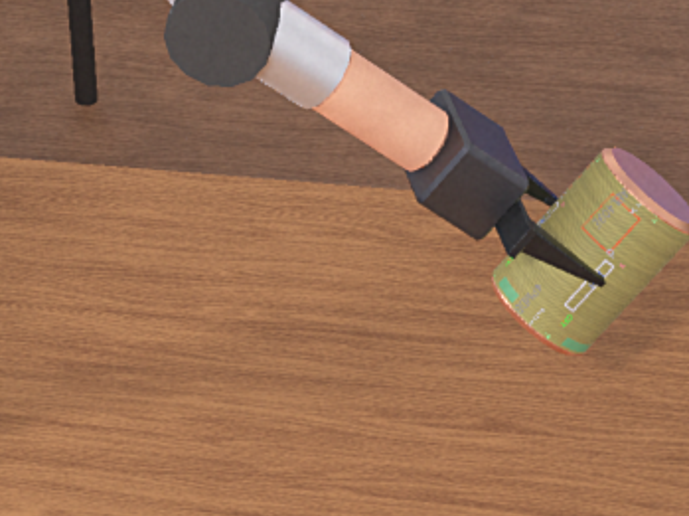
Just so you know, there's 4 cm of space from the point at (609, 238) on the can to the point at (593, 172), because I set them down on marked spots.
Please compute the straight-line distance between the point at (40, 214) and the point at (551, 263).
The direct distance between the point at (40, 214) and the point at (551, 263) works out to 52 cm.

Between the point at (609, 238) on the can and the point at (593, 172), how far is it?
A string stretched from the point at (609, 238) on the can to the point at (593, 172) would measure 4 cm.

